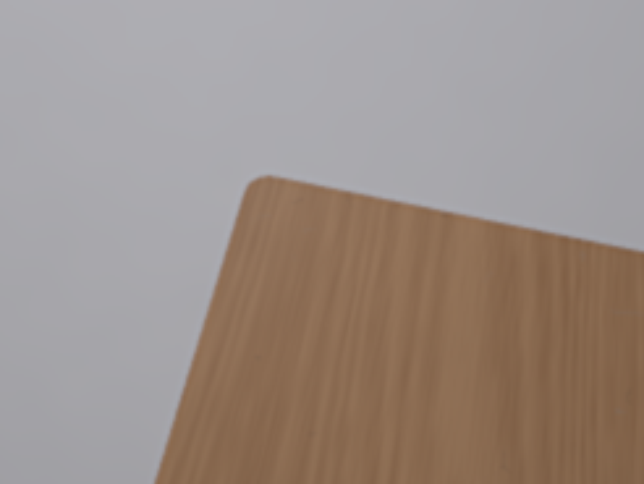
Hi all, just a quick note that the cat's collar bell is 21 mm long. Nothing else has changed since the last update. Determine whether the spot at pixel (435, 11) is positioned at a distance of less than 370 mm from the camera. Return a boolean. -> true
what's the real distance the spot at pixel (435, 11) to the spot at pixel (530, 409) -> 187 mm
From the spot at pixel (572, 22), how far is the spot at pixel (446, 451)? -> 211 mm
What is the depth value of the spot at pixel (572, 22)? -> 320 mm
